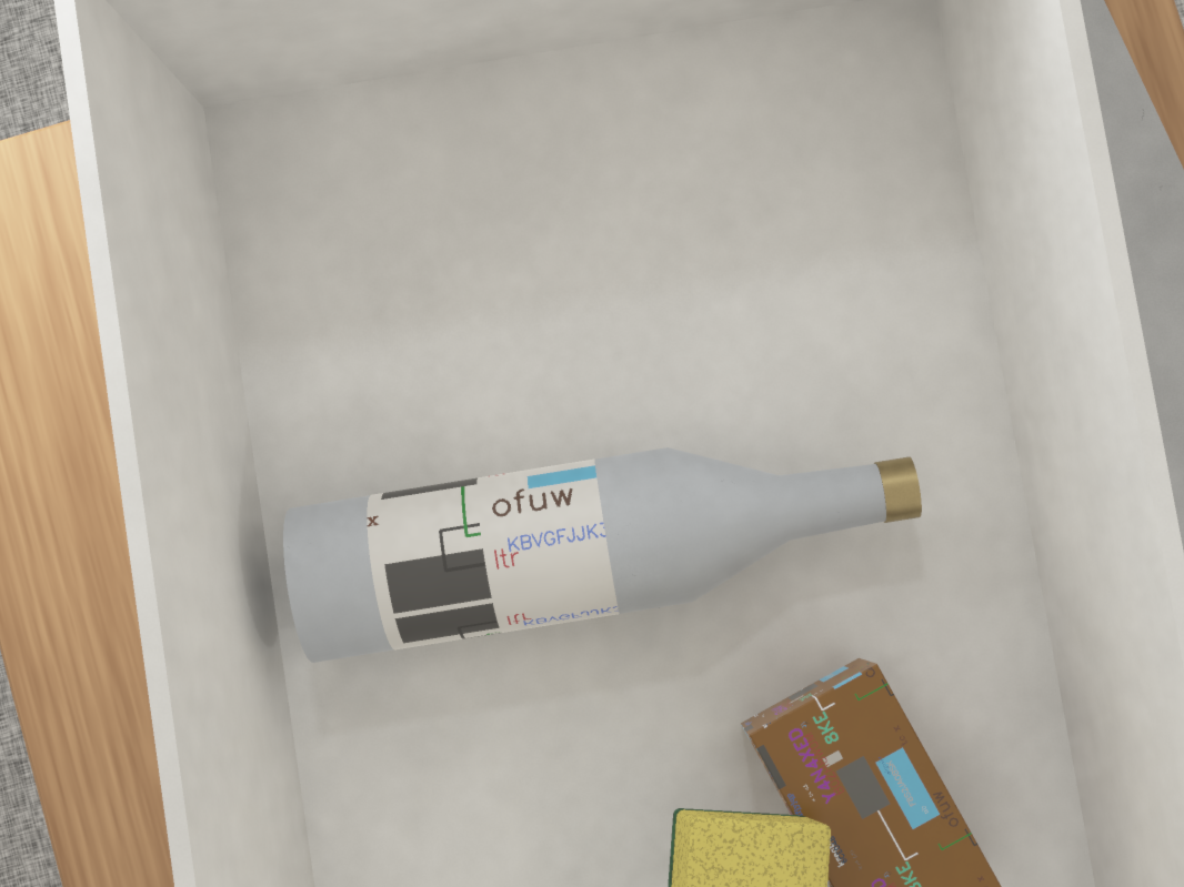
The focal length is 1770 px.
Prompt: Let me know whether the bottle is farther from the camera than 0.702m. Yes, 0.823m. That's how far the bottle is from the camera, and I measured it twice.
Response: Yep.

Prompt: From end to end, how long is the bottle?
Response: ~0.301m.

